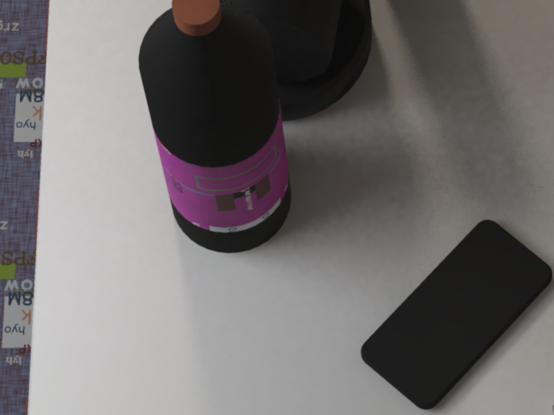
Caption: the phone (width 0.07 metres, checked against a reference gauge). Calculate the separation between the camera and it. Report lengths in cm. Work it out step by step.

Real size ≈ 7.0 cm (given)
Opposite edges: (422, 282), (490, 345)
Size in the image = √((490 - 422)² + (345 - 282)²) = 93 px
Focal length ≈ 2710 px
Depth = focal length · real size / size in the image = 2710 · 7.0 / 93 = 204.0 cm
